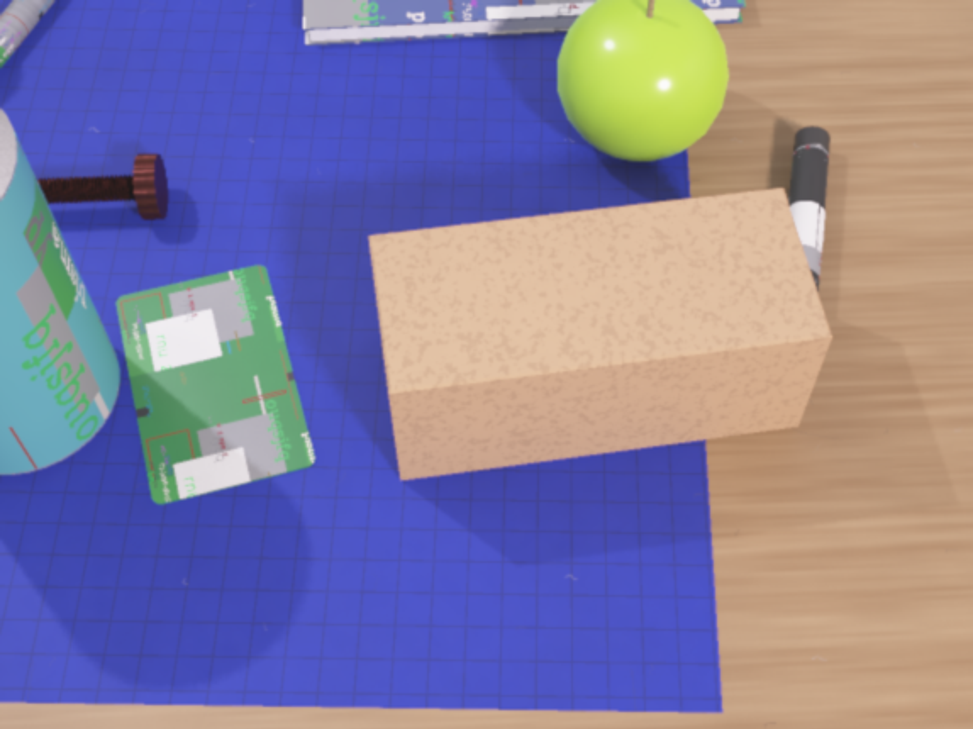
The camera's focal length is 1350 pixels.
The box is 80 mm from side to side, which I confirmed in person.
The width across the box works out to 80 mm.
